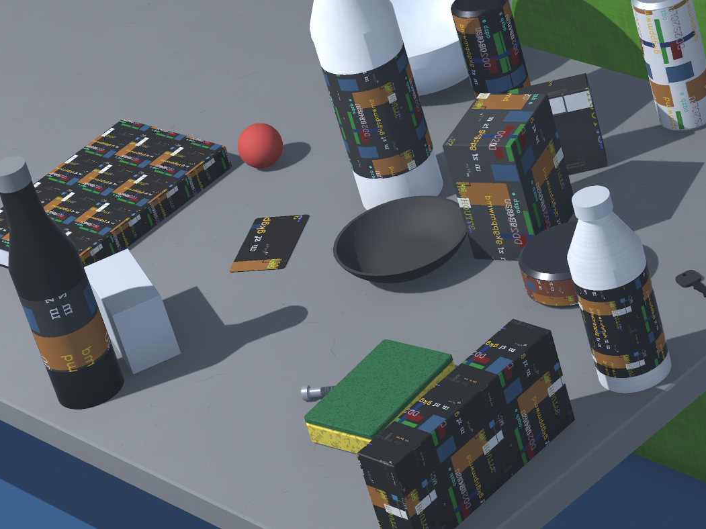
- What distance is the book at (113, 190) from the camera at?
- Roughly 2.82 m from the viewpoint.
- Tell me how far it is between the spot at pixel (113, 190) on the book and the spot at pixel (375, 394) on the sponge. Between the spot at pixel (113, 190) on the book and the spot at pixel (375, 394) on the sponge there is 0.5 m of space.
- The stated value is 0.5 m.
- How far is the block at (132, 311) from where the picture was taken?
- 2.58 m.
